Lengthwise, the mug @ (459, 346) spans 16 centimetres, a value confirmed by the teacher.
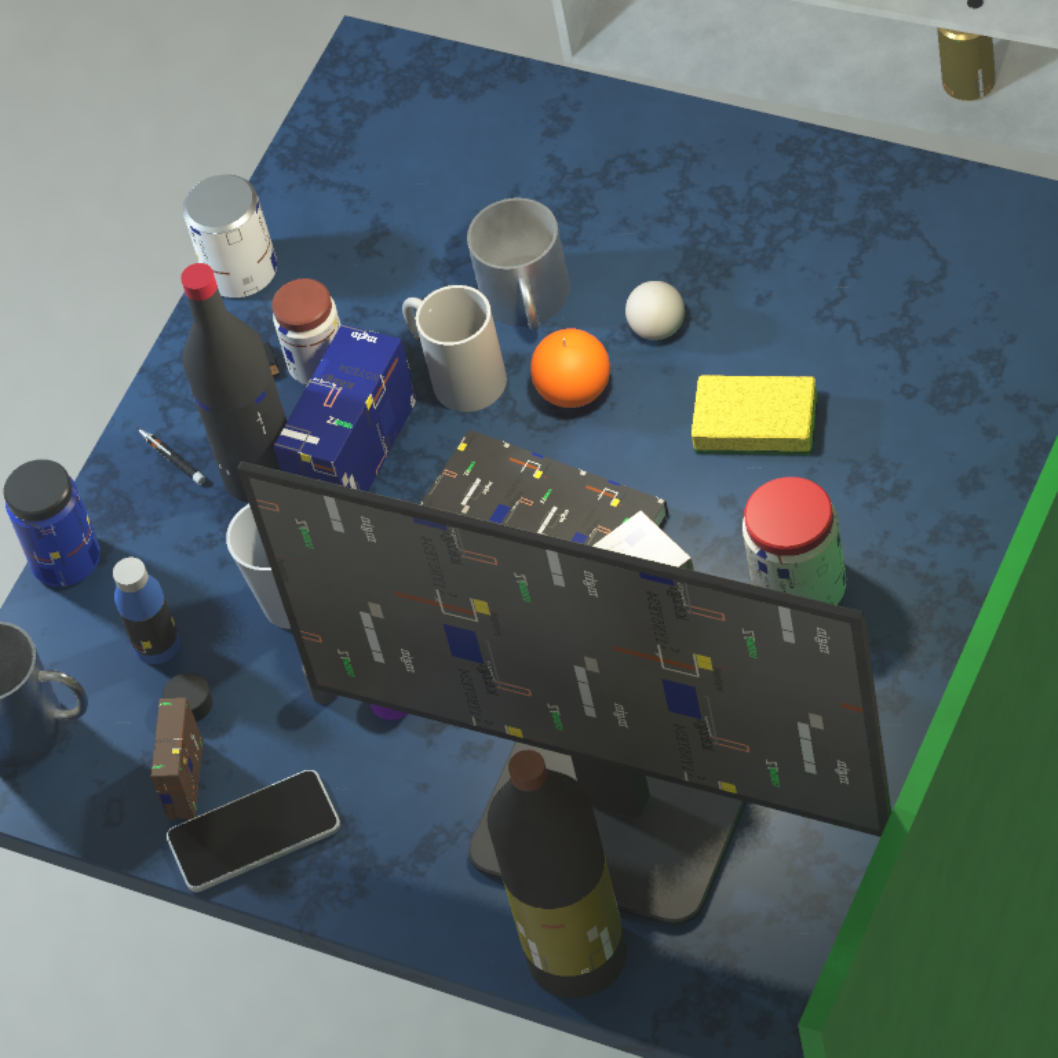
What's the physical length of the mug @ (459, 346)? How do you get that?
Real size ≈ 16.0 cm (as stated)
No estimate is needed, so the answer is 16.0 cm.
